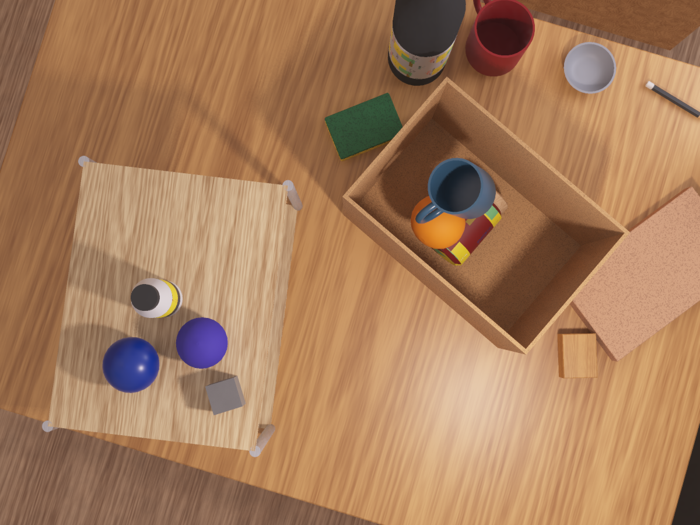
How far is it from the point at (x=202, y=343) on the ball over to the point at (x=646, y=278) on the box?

65.5 centimeters.

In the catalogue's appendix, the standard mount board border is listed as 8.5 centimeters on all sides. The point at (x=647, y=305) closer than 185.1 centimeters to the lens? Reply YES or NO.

YES.

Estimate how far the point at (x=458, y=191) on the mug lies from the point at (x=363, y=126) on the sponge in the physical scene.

20.8 centimeters.

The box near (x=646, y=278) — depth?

132.8 centimeters.

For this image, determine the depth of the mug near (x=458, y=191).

121.6 centimeters.

